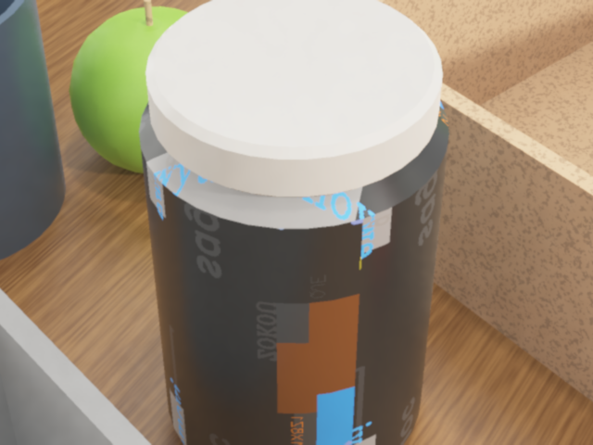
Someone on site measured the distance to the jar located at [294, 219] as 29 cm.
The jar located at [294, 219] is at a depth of 29 cm.
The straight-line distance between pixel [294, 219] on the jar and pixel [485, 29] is 21.3 cm.
